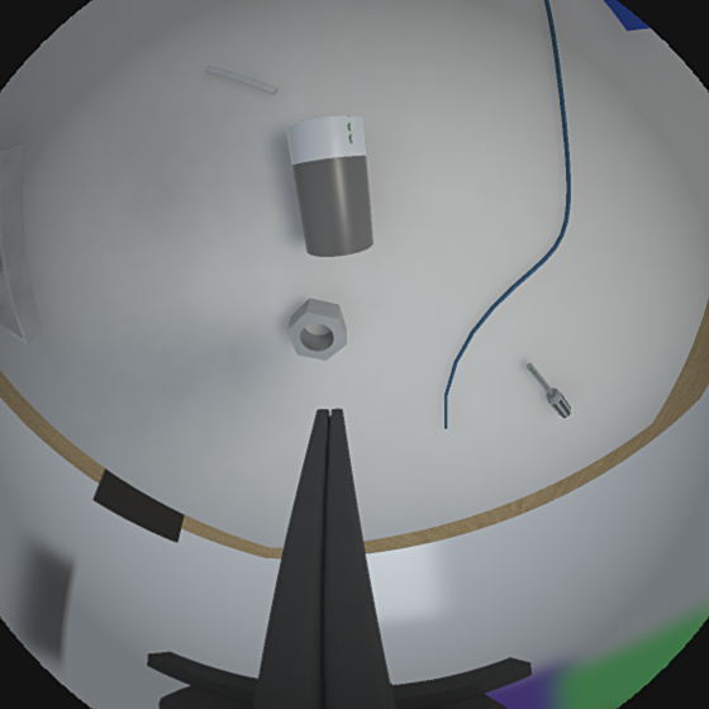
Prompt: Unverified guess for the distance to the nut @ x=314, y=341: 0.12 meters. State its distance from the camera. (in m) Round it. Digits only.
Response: 0.17

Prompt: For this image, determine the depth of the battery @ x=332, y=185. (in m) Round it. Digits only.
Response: 0.09

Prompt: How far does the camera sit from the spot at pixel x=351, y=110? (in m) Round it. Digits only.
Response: 0.1

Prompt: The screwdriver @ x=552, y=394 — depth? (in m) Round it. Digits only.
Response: 0.22

